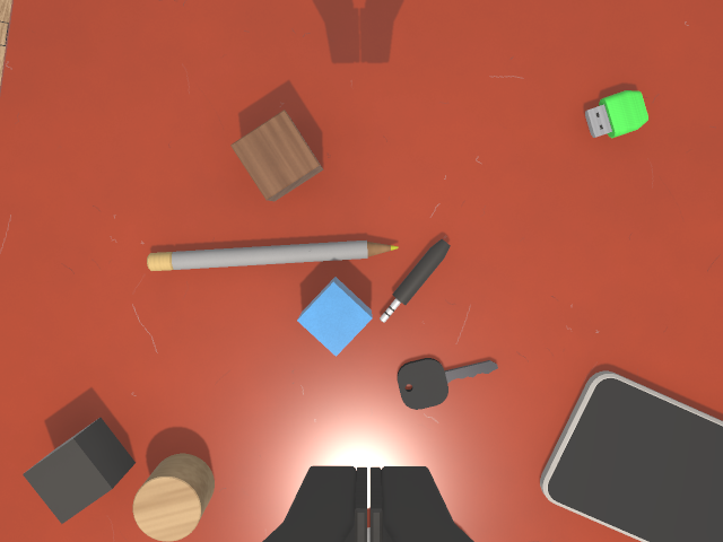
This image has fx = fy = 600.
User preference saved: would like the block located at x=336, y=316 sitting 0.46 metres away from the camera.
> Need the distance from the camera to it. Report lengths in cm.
28.7
